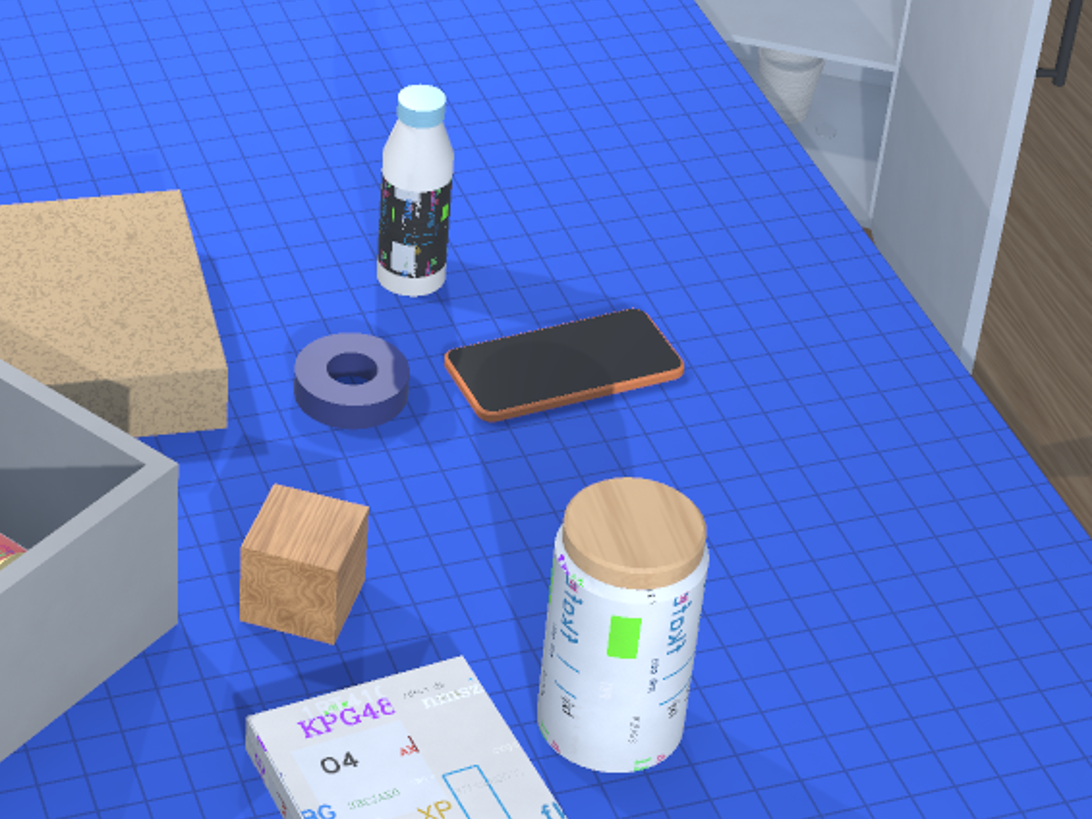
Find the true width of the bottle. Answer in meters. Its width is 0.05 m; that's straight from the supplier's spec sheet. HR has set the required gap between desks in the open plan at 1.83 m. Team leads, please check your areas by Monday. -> 0.05 m
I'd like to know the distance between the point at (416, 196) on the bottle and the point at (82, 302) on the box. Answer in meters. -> around 0.25 m
